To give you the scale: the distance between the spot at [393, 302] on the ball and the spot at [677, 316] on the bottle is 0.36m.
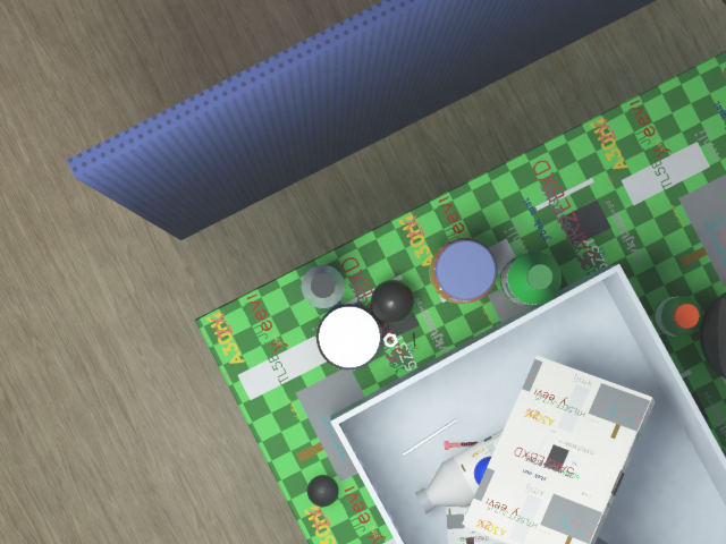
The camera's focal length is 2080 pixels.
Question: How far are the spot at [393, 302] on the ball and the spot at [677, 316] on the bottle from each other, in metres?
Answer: 0.36m

